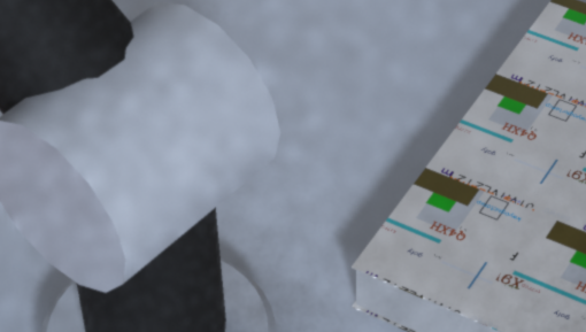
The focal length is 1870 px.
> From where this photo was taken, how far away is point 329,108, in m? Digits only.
1.083
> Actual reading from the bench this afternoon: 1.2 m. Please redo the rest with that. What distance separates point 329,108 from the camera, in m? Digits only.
1.2
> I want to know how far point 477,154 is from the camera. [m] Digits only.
1.118
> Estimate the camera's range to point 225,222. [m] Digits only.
1.136
